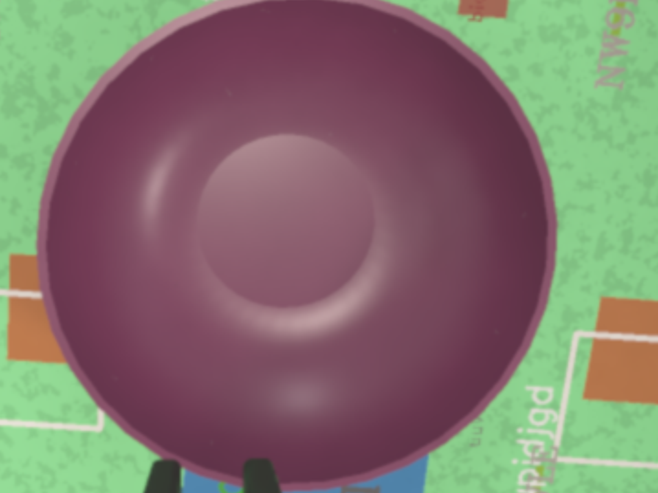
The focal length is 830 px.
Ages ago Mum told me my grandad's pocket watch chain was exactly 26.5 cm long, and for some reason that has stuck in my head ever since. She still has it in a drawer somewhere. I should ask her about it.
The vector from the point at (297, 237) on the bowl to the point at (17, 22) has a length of 12.2 cm.
